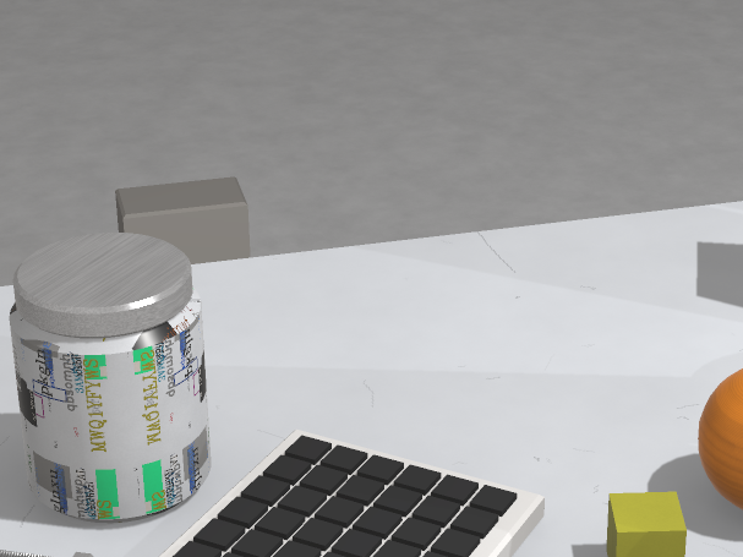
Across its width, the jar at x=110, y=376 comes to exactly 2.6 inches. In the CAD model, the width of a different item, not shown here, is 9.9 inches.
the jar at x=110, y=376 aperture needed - 2.6 inches
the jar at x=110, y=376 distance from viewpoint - 26.3 inches
